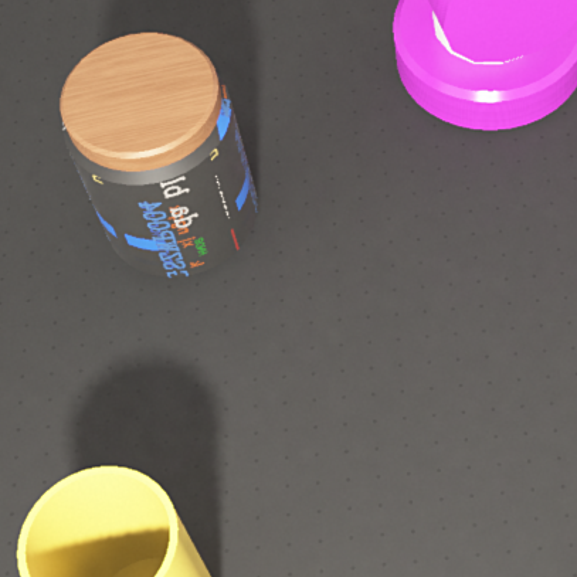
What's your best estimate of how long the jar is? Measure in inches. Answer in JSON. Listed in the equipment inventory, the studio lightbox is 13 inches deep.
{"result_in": 5.2}
